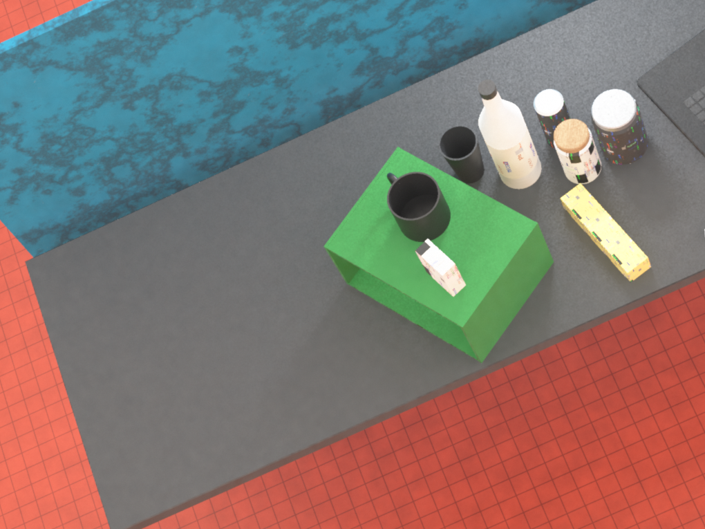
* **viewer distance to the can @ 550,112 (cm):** 385
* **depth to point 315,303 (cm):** 396
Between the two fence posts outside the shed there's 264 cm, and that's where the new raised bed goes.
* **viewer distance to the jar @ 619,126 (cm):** 380
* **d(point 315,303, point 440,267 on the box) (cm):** 38
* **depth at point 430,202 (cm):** 380
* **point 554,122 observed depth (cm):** 387
